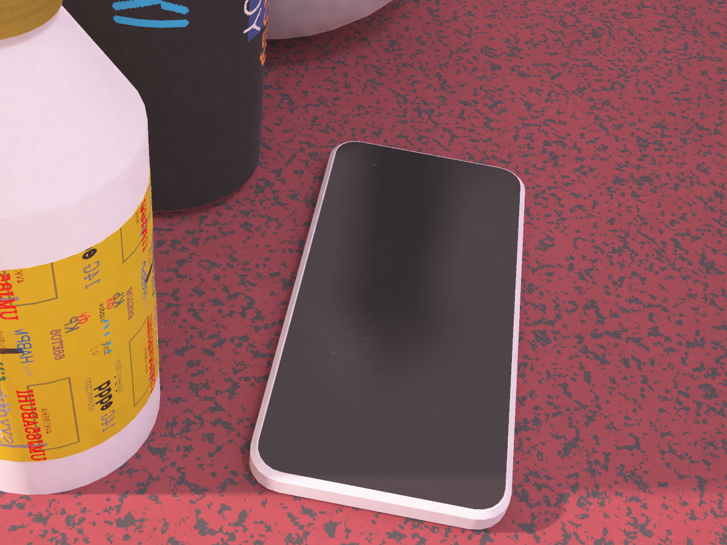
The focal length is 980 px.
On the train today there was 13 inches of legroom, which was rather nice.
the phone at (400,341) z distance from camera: 11 inches.
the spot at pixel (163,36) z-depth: 11 inches.
